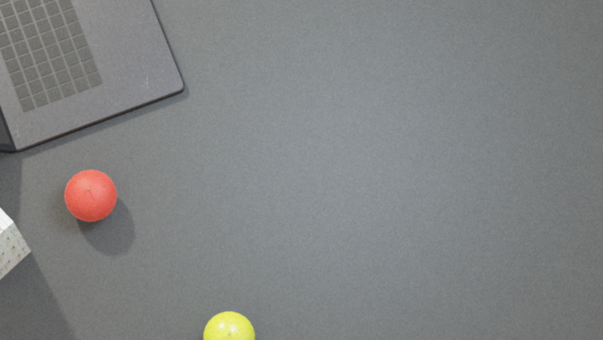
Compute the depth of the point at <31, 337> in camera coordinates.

1.99 meters

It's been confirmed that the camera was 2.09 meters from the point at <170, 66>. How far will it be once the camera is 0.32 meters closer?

1.77 meters

